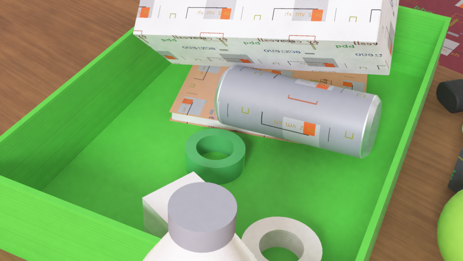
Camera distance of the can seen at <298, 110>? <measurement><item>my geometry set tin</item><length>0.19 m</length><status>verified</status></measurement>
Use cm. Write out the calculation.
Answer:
Actual span ~ 13.8 cm
Endpoints: (216, 90), (377, 128)
Span in pixels = sqrt((377 - 216)**2 + (128 - 90)**2) = 165 px
Focal length ~ 610 px
Distance = focal length * actual span / span in pixels = 610 * 13.8 / 165 = 51.0 cm
